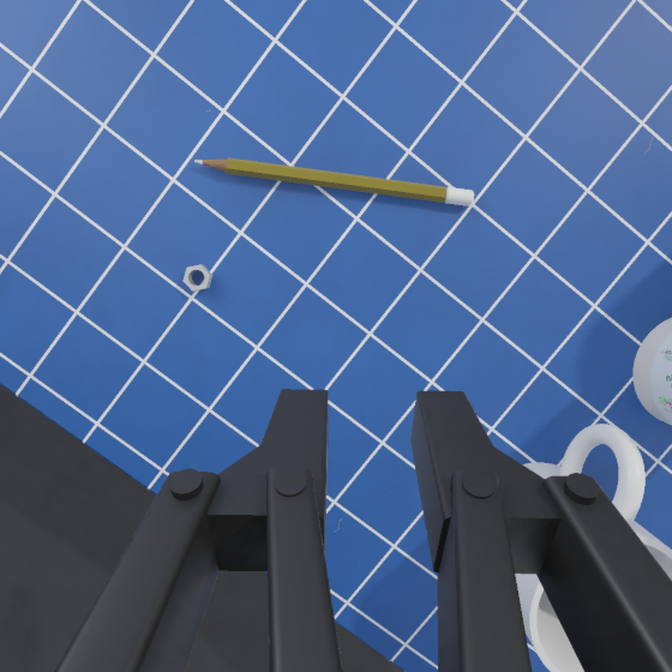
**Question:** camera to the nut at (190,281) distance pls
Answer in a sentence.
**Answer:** The camera is separated from the nut at (190,281) by 10.2 in.

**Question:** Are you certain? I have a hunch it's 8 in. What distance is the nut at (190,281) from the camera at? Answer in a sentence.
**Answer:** Along the camera's viewing axis, the nut at (190,281) is 10.2 in out.

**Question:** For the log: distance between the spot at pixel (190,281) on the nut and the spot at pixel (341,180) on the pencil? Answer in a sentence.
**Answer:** Measured point to point, the spot at pixel (190,281) on the nut and the spot at pixel (341,180) on the pencil are 3.8 in apart.

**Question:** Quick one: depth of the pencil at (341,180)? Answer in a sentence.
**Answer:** Measured from the camera, the pencil at (341,180) is 9.9 in away.

